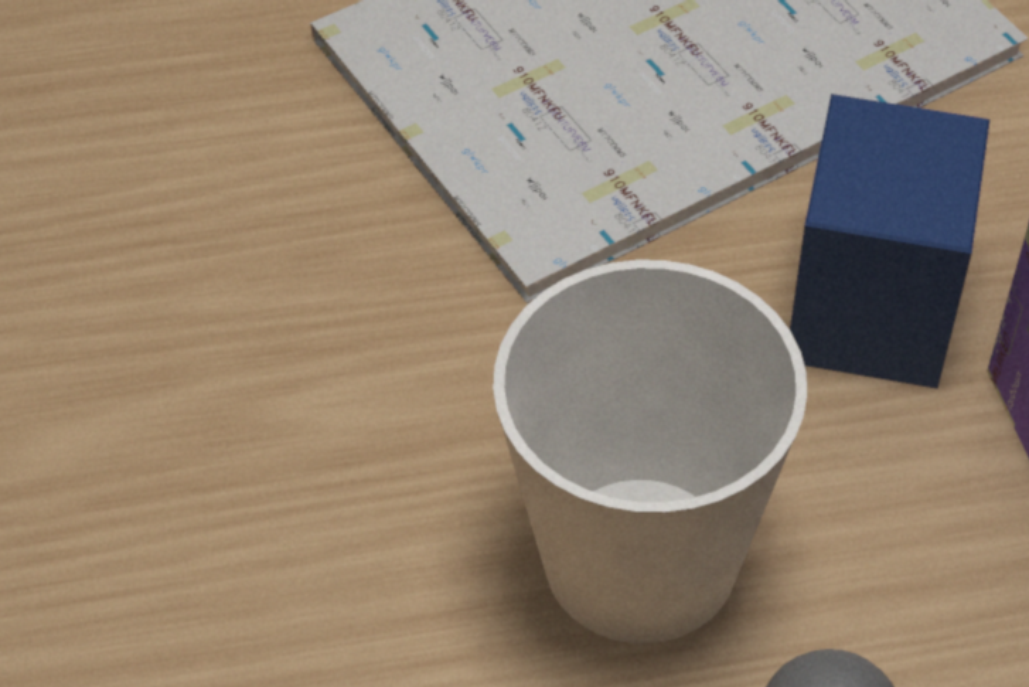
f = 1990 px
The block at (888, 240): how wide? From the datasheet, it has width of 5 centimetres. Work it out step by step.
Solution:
Actual size = 5.0 cm (from the question)
No estimate is needed, so the answer is 5.0 cm.
